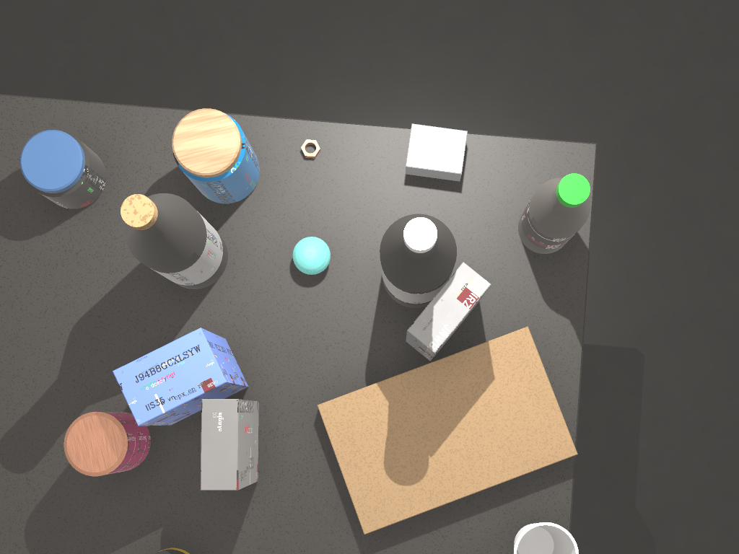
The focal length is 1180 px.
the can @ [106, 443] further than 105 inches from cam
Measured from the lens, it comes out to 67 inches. no
